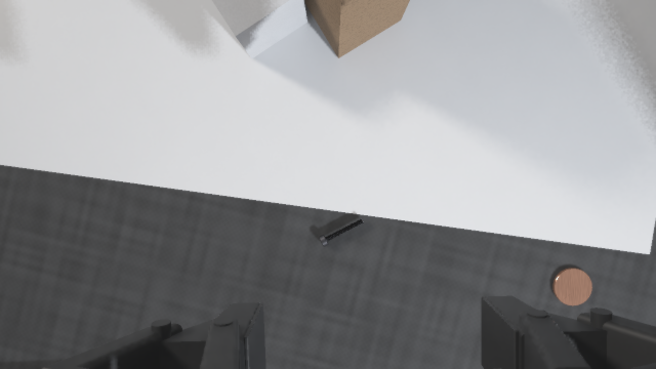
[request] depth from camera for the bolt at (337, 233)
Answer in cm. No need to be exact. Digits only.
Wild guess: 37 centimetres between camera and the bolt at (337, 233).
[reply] 22
